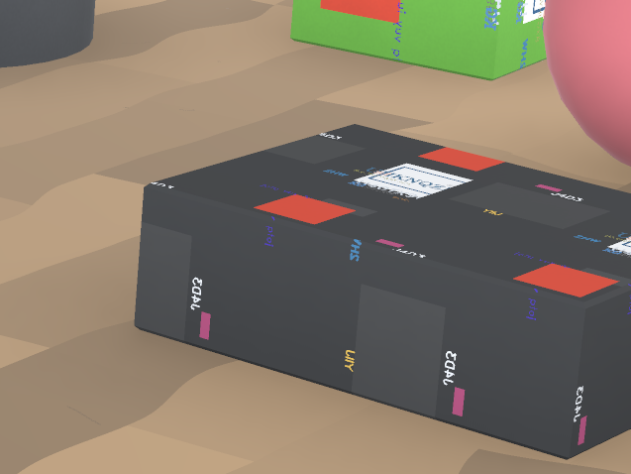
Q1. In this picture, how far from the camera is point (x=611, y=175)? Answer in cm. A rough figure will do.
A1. The camera sees point (x=611, y=175) at a depth of 73 centimeters.

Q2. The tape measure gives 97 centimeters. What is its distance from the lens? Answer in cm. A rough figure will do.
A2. The scene depth at point (x=611, y=175) is 97 centimeters.

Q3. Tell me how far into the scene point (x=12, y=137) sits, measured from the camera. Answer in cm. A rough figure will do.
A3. In camera coordinates, point (x=12, y=137) has a depth of 95 centimeters.

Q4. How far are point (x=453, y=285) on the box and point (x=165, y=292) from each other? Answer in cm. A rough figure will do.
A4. Point (x=453, y=285) on the box and point (x=165, y=292) are 8 centimeters apart.

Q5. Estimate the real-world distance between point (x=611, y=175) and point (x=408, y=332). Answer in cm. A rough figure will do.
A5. Taking depth into account, point (x=611, y=175) and point (x=408, y=332) are 24 centimeters apart.

